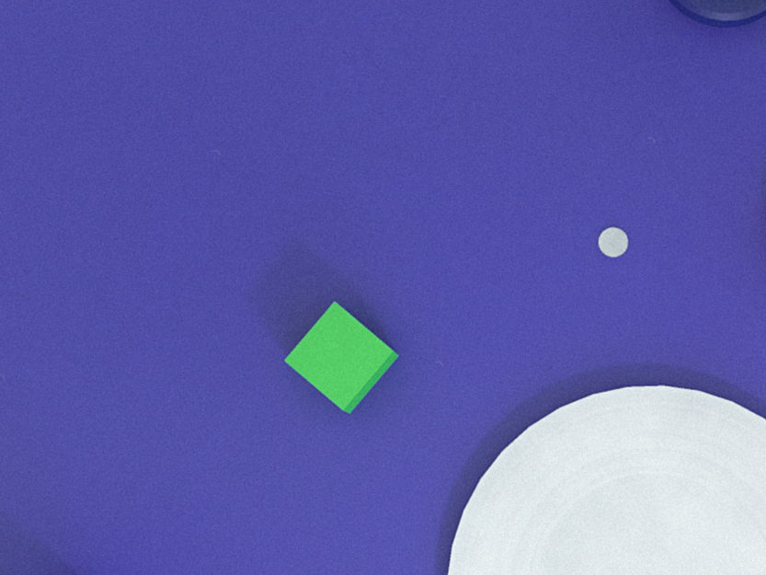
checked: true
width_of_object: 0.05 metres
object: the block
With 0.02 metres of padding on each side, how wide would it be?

0.09 metres

